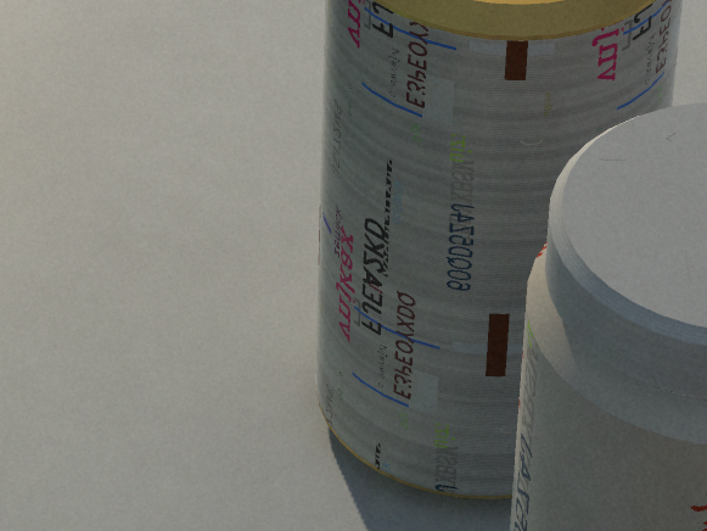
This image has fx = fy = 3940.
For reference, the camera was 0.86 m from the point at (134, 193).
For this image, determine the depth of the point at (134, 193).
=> 0.86 m
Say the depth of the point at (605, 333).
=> 0.63 m
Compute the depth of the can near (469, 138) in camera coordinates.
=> 0.73 m
